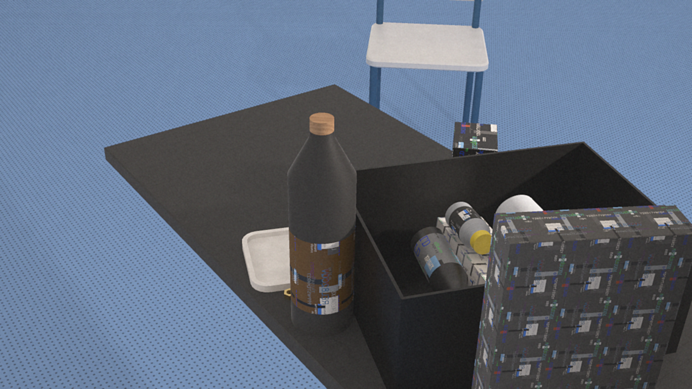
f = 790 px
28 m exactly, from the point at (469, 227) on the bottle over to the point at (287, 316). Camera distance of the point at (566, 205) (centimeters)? around 128 centimeters
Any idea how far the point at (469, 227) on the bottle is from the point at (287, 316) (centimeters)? I think there's been a mix-up: it looks like 28.5 centimeters, not 28 m.
